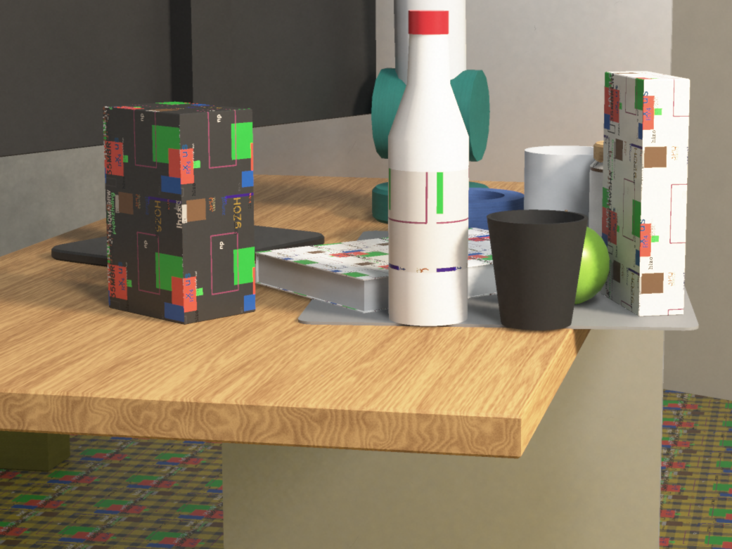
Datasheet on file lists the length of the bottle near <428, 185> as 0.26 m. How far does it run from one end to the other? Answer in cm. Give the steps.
Physical size: about 26.0 cm (as stated)
So the length is 26.0 cm.
